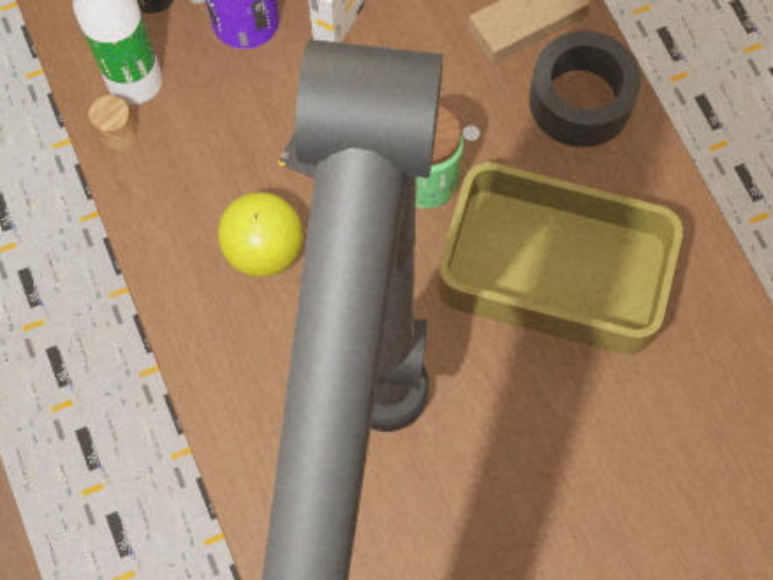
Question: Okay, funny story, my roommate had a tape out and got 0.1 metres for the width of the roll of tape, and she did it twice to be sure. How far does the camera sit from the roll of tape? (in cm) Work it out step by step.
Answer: Actual size: about 10.0 cm (given)
Opposite edges: (534, 72), (633, 105)
Size in pixels = sqrt((633 - 534)^2 + (105 - 72)^2) = 104 px
Focal length: about 1170 px
Distance = focal length * actual size / size in pixels = 1170 * 10.0 / 104 = 112.5 cm
